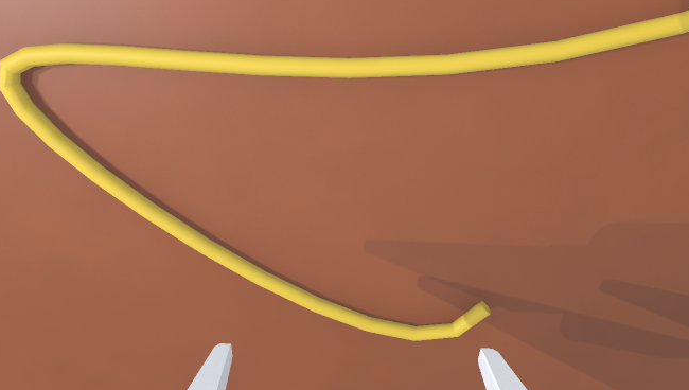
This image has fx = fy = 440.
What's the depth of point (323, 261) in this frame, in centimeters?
20 centimetres.
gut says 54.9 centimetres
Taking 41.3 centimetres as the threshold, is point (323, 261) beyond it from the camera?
Nope.
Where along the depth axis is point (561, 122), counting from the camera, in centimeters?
17 centimetres.
